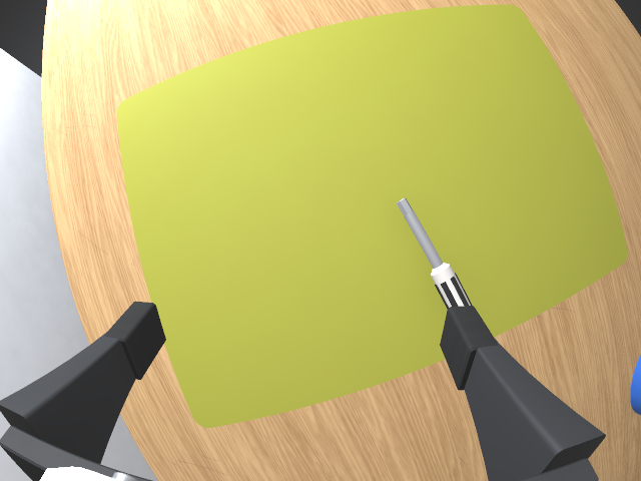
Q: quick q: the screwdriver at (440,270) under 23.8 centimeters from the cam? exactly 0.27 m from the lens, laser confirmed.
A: No.
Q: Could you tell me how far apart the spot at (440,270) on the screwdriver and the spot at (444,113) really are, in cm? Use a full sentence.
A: Measured in 3D, the distance from the spot at (440,270) on the screwdriver to the spot at (444,113) is 15.7 centimeters.
